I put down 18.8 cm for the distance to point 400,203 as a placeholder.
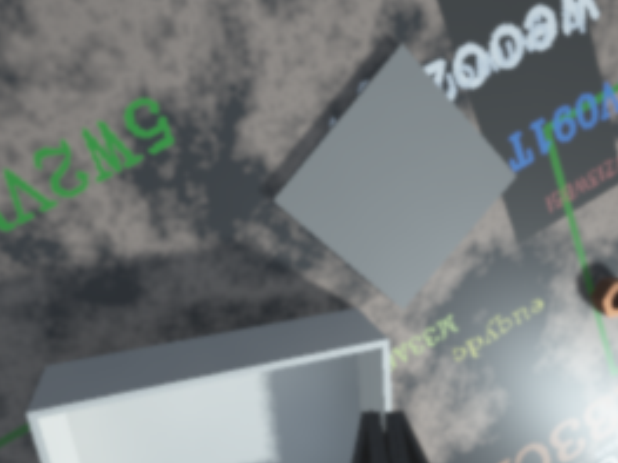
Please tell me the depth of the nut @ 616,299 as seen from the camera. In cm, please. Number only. 29.3
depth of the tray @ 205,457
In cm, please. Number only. 24.8
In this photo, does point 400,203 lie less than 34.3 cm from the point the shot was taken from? yep
